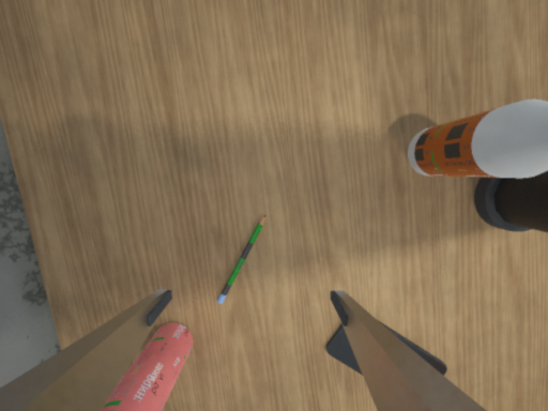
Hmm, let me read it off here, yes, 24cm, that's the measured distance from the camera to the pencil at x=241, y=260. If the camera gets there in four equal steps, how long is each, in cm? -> 6 centimetres
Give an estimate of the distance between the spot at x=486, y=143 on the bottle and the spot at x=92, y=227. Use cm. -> 32.5 centimetres
